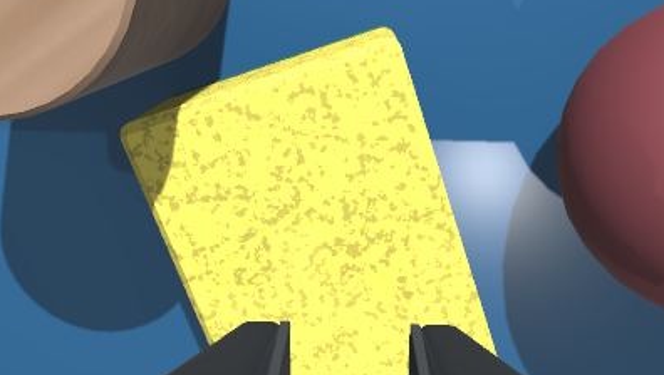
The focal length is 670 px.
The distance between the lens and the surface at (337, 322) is 14.2 cm.
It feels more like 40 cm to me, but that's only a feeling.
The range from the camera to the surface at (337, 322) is 14.2 cm.
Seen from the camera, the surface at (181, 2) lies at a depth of 11.9 cm.
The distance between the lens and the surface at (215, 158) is 13.2 cm.
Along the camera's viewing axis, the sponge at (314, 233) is 13.6 cm out.
